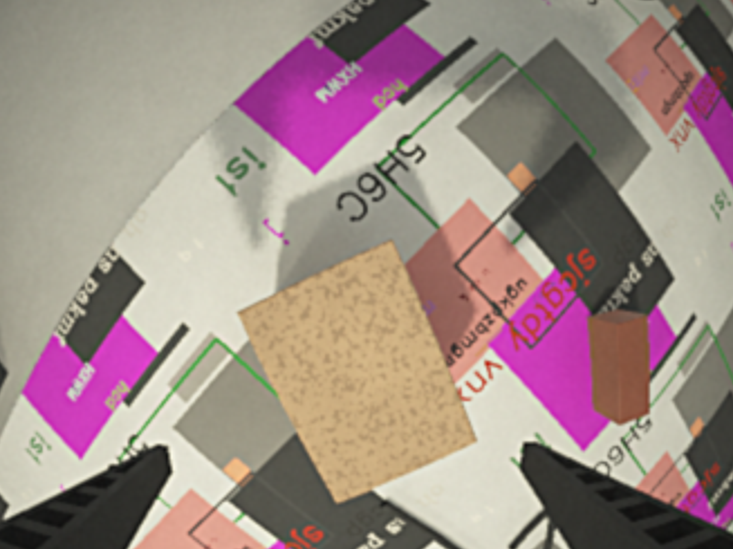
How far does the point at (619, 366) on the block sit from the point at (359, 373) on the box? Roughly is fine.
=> My estimate is 16 centimetres.
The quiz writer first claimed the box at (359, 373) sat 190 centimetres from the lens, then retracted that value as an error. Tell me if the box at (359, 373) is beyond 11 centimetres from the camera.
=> Yep.
